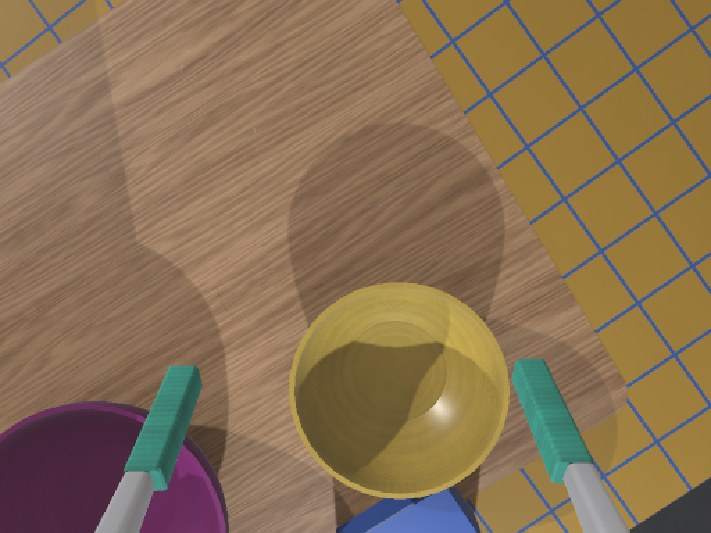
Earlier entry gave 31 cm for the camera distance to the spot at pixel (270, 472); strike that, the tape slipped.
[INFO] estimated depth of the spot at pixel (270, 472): 32 cm.
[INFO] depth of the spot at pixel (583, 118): 30 cm.
